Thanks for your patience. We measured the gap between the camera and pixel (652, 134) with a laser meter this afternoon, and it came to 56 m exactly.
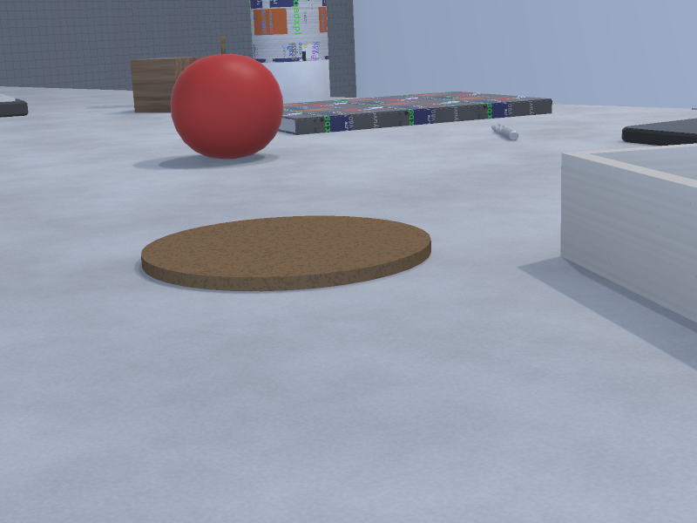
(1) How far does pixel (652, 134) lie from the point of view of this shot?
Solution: Roughly 55.7 centimeters. The 56 m figure must have the wrong number or unit.
